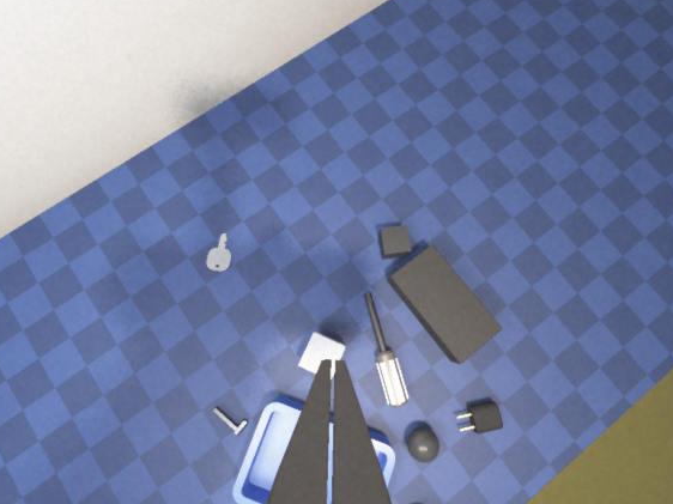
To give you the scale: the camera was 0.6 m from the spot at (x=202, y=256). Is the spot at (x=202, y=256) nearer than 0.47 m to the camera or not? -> nope
